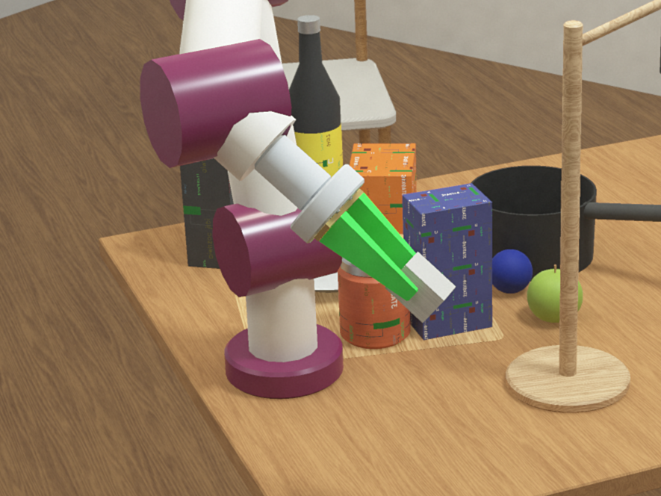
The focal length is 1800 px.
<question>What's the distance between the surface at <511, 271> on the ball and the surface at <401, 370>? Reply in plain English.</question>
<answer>23 cm or so.</answer>
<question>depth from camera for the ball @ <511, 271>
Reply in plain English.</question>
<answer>Around 228 cm.</answer>
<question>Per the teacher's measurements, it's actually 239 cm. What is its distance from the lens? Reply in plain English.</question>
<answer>According to the information above, 239 cm.</answer>
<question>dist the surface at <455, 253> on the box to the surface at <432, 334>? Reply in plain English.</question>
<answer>I get 11 cm.</answer>
